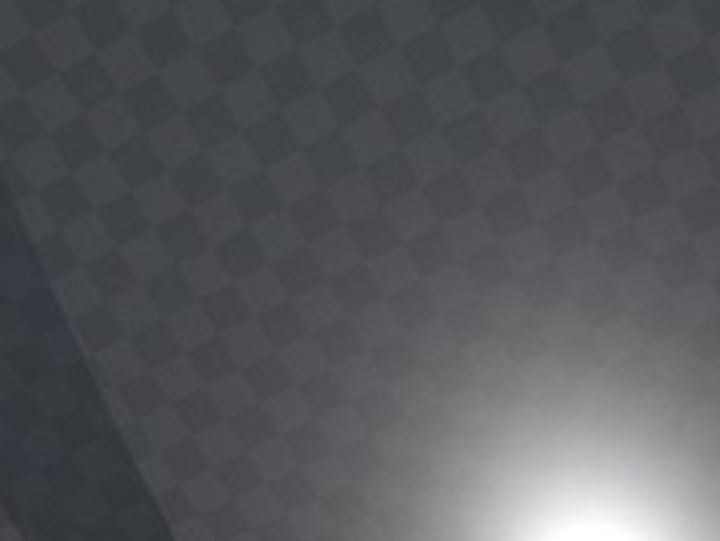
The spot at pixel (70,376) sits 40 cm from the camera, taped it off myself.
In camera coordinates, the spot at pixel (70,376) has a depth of 40 cm.
